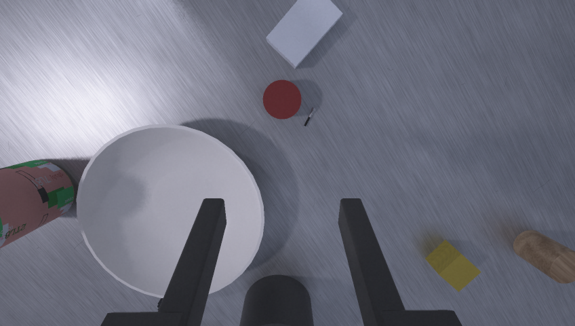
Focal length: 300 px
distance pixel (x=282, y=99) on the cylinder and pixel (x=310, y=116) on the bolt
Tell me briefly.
The distance from pixel (x=282, y=99) on the cylinder to pixel (x=310, y=116) on the bolt is 4.2 cm.
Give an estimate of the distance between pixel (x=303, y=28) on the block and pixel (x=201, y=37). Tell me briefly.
Measured in 3D, the distance from pixel (x=303, y=28) on the block to pixel (x=201, y=37) is 10.2 cm.
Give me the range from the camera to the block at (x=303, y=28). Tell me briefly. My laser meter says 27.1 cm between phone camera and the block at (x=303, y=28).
The range from the camera to the block at (x=303, y=28) is 27.1 cm.
